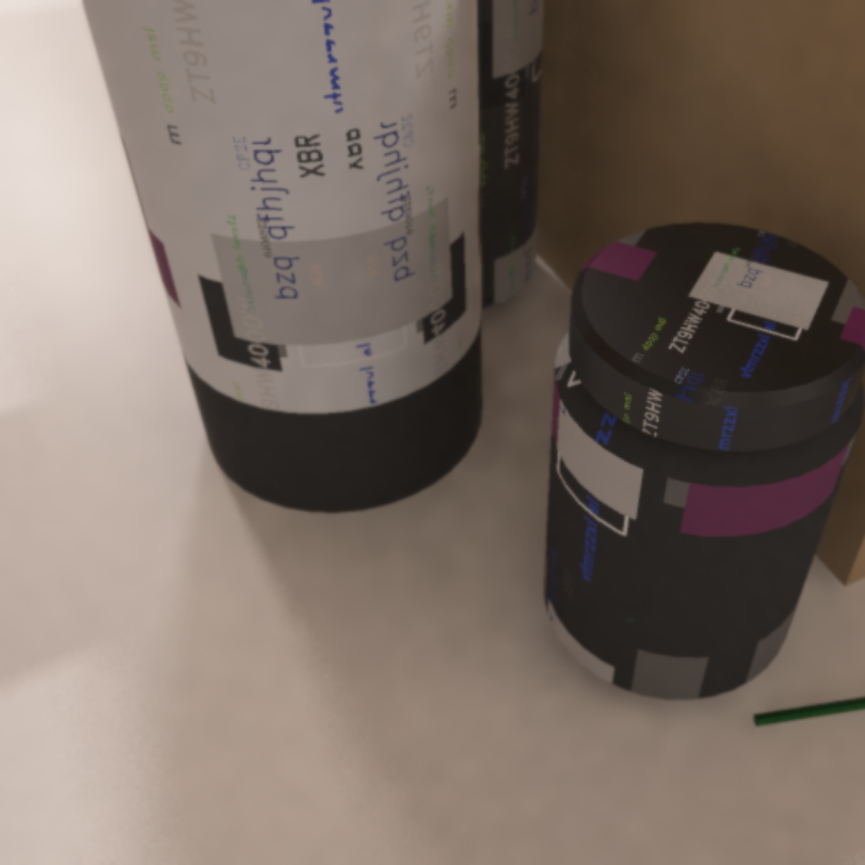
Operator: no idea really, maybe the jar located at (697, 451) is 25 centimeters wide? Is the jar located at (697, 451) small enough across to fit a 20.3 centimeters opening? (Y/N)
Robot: Y
